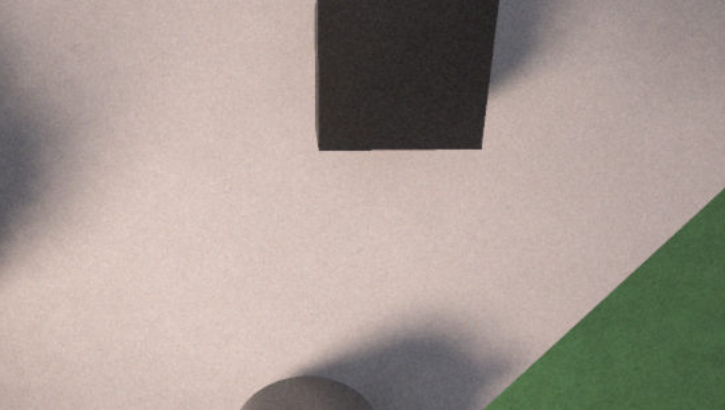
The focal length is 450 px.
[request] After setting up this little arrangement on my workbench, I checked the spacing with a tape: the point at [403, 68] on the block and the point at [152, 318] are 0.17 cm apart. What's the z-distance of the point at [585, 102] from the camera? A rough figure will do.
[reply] 0.21 m.
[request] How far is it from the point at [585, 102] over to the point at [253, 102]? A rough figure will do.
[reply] 0.15 m.
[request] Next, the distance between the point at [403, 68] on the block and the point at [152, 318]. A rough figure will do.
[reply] It looks closer to 0.17 m, so I'd double-check that 0.17 cm.
